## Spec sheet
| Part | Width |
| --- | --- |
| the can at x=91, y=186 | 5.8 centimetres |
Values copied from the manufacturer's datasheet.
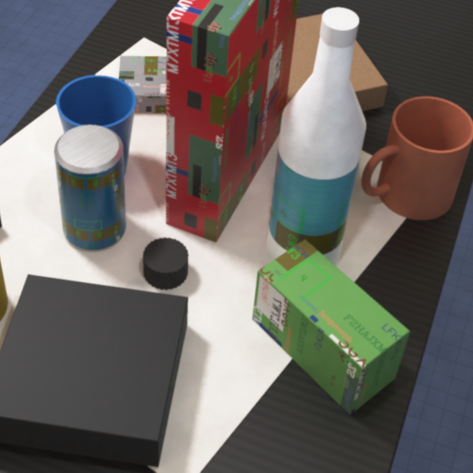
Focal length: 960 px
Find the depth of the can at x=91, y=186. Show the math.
Actual size ≈ 5.8 cm (as stated)
Endpoints: (58, 189), (124, 186)
Size in the image = √((124 − 58)² + (189 − 186)²) = 66 px
Distance from the camera = focal length × actual size / size in the image = 960 × 5.8 / 66 = 84.4 cm
